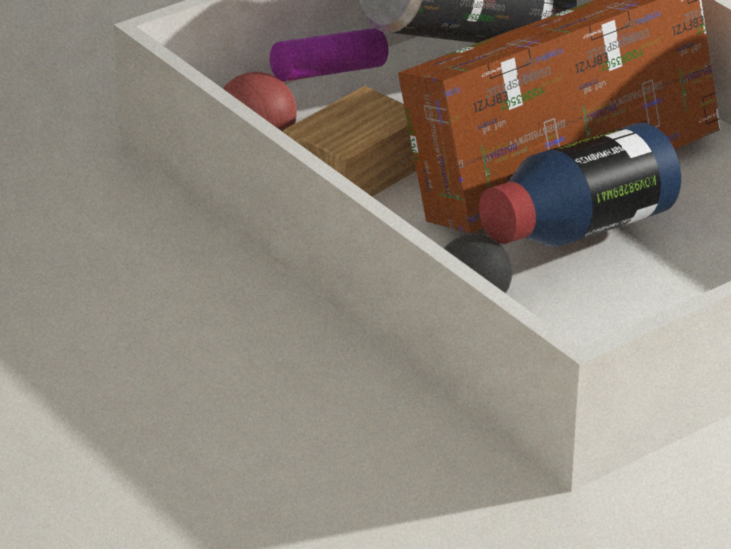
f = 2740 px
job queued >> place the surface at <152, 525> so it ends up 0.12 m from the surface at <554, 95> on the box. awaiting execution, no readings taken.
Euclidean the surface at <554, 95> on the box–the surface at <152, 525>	0.35 m
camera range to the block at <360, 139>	1.5 m
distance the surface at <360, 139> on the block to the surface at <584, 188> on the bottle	0.15 m
